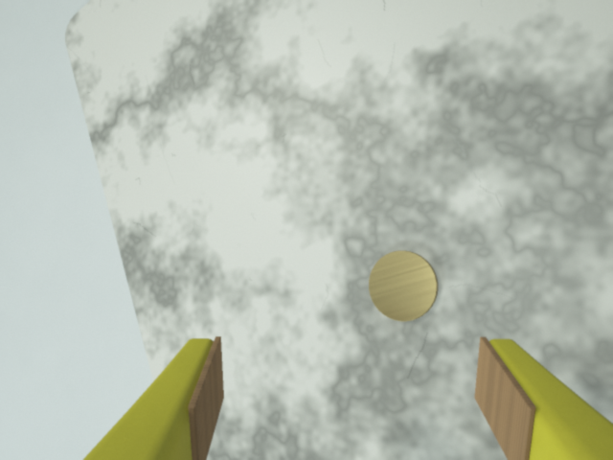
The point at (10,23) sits 29 cm from the camera.
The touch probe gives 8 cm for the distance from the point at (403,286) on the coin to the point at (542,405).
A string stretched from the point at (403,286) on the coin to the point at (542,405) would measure 8 cm.
